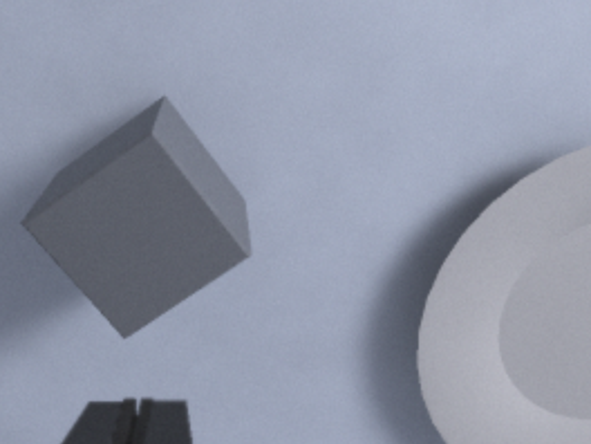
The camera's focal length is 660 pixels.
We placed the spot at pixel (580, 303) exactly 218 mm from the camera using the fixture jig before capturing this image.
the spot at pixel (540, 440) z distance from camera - 232 mm.
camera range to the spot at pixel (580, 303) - 218 mm.
